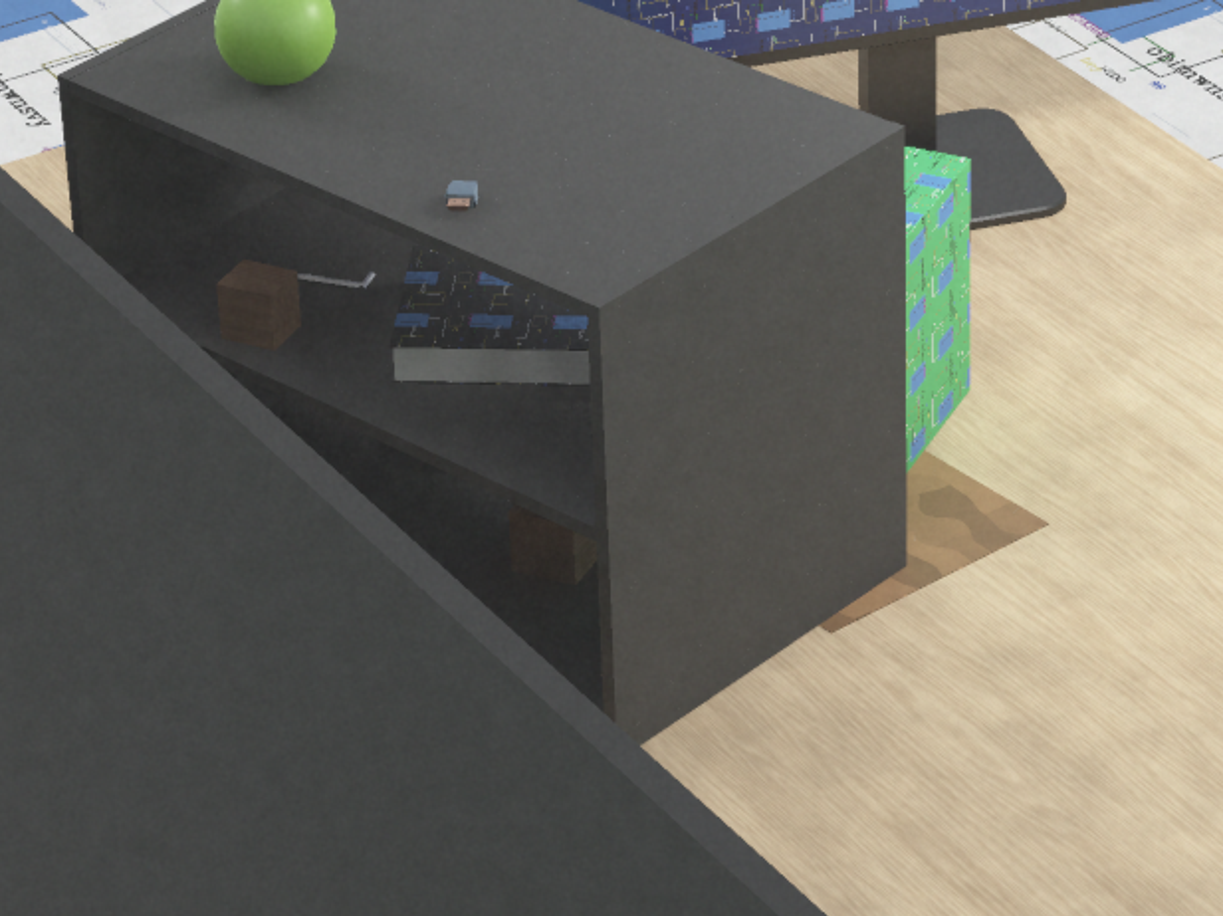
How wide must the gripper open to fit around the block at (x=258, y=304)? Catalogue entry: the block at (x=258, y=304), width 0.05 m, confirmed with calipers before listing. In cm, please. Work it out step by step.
Actual size = 5.0 cm (given)
So the width is 5.0 cm.
